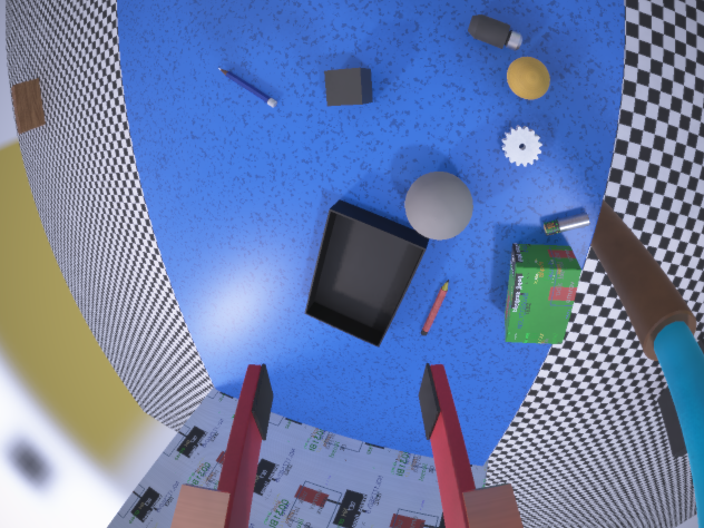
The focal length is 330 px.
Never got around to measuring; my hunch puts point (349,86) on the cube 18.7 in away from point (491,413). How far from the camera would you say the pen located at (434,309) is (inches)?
15.8
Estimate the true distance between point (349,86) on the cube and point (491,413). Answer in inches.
20.4
